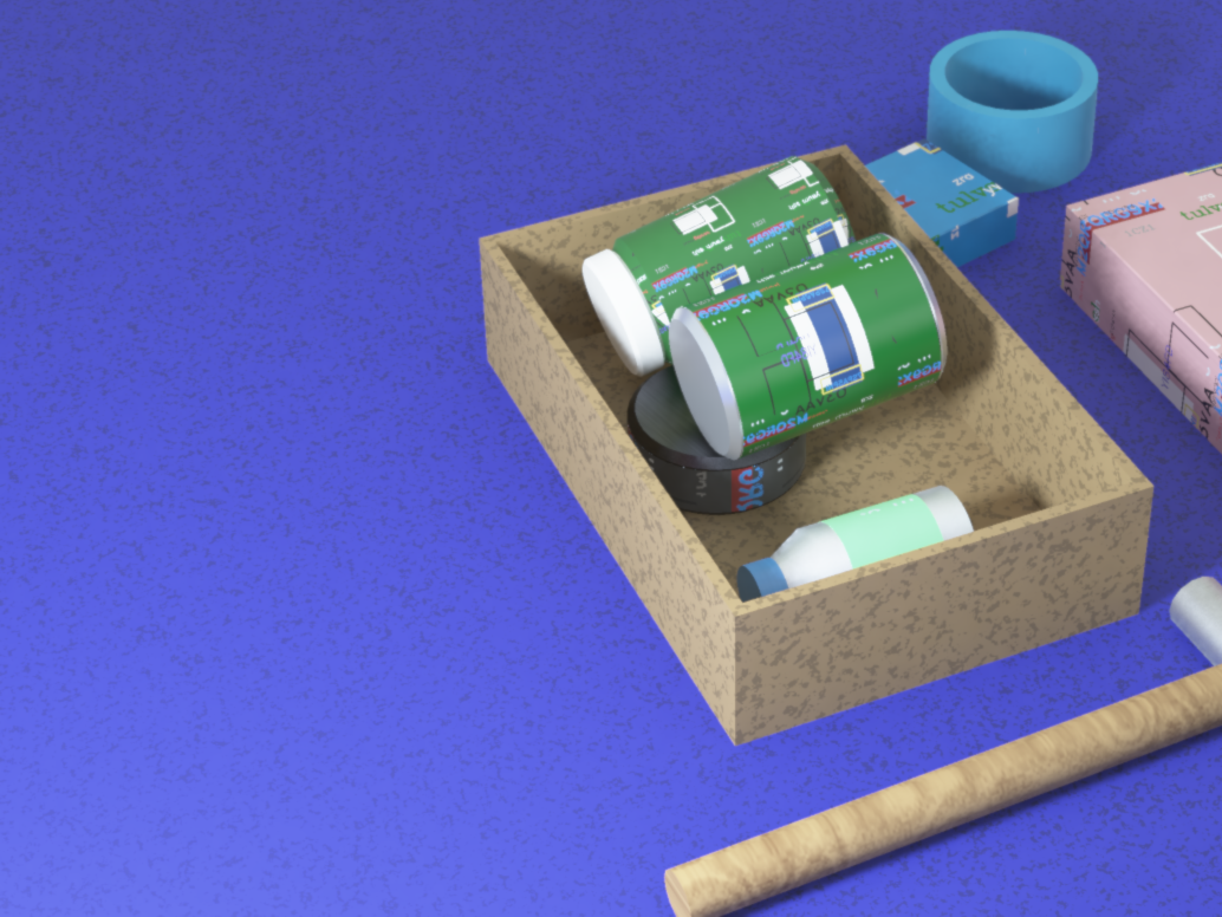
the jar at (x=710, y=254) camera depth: 1.323 m
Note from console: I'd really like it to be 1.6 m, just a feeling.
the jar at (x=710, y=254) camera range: 1.323 m
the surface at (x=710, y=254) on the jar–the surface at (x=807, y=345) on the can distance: 0.102 m
